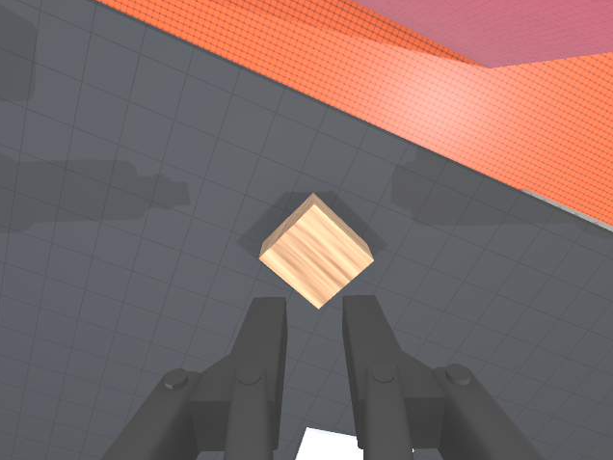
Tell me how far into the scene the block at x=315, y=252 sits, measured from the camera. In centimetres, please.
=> 21.4 cm
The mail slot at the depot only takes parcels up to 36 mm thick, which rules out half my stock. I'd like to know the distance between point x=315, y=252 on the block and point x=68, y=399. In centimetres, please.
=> 24 cm
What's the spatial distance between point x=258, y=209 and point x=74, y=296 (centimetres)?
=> 14.7 cm
